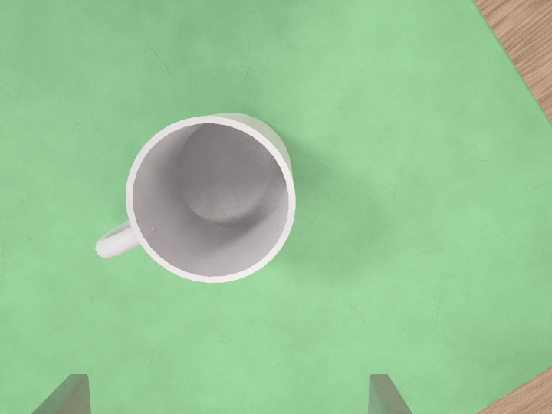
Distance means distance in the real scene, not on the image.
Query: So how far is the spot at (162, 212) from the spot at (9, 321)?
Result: About 16.2 centimeters, straight-line.
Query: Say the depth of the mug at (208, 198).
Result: 29.8 centimeters, roughly.
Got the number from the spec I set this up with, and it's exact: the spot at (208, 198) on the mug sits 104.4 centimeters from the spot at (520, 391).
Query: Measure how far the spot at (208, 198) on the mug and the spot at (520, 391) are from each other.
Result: Using the given value, 104.4 centimeters.
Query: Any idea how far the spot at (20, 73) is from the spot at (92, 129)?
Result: I get 5.4 centimeters.
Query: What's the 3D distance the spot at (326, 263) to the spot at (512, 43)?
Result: Straight line: 79.7 centimeters.
